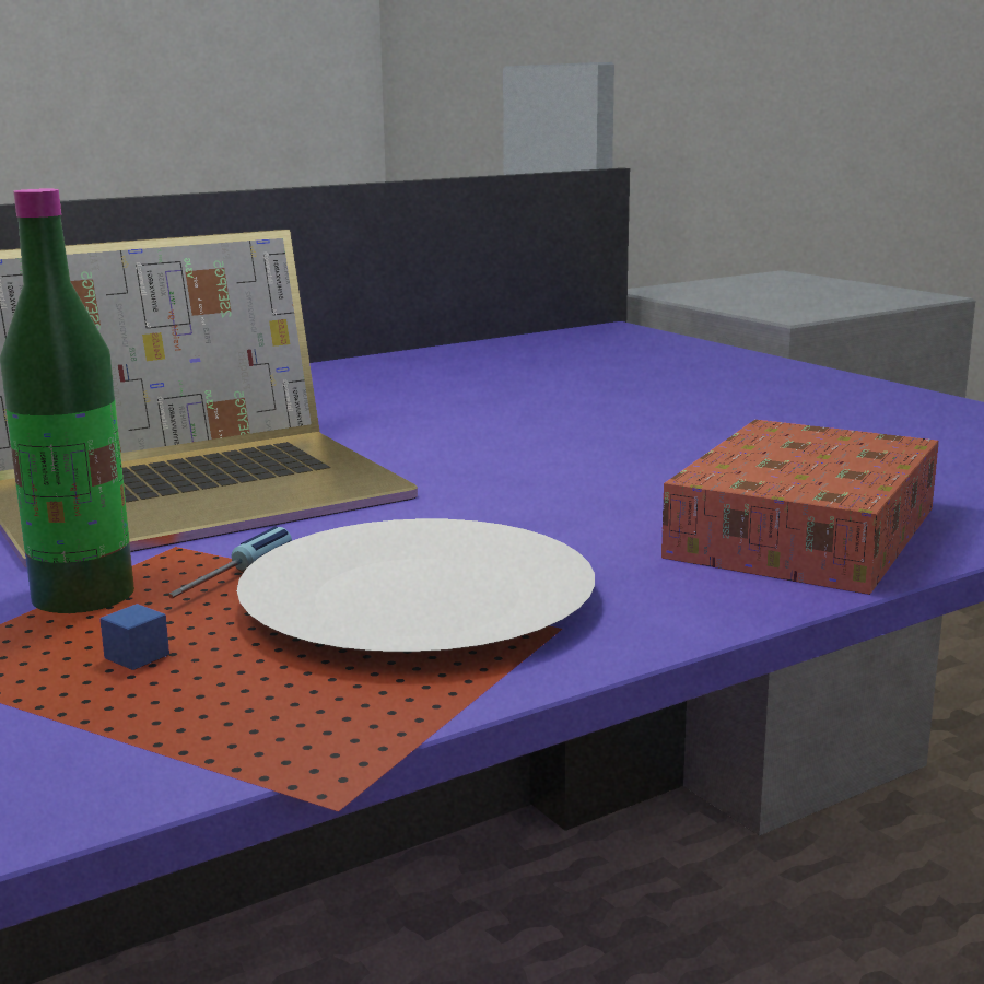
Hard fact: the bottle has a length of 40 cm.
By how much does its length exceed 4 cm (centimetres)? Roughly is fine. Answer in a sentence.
It works out to 36 cm.
